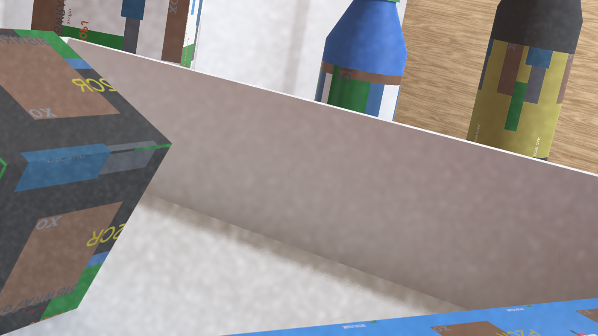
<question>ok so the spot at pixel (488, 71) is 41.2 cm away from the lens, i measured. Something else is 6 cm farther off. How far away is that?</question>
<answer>47.2 cm.</answer>
